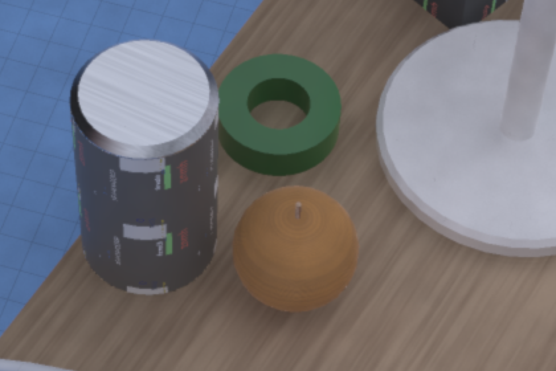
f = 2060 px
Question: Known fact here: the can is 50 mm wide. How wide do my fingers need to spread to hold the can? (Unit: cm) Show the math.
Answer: True size = 5.0 cm (given)
No estimate is needed, so the answer is 5.0 cm.
